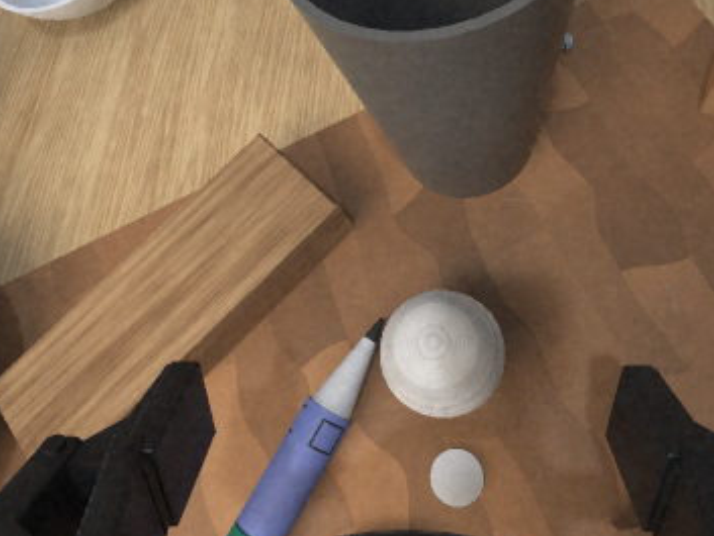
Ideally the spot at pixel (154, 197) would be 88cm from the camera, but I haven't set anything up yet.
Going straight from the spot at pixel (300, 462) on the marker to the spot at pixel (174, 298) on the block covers 8cm.
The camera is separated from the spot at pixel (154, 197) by 27cm.
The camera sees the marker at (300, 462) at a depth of 19cm.
